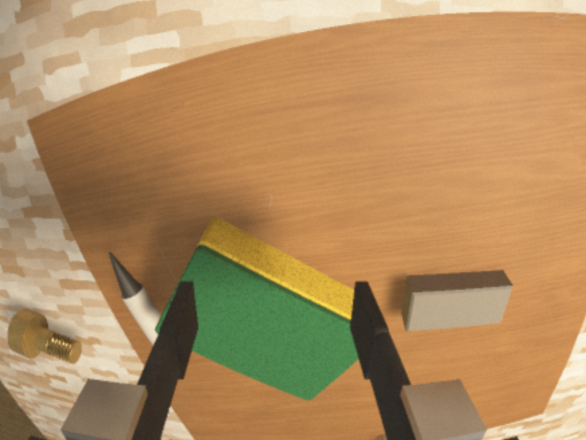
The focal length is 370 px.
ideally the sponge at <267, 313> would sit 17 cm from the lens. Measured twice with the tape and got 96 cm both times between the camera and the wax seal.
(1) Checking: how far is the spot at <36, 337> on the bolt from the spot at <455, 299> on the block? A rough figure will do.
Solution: 29 cm
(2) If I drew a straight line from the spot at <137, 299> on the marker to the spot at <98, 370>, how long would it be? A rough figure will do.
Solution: 13 cm
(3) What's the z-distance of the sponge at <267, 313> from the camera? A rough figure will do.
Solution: 18 cm
